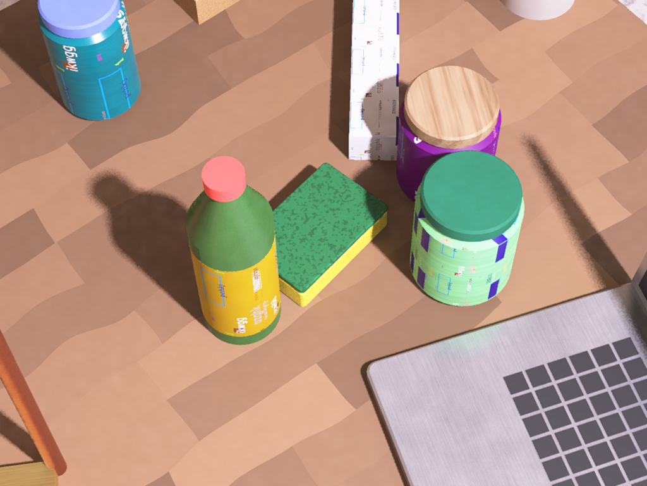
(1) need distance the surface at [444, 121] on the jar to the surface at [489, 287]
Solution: 140 millimetres
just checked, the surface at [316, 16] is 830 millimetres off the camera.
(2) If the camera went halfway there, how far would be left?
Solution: 415 millimetres
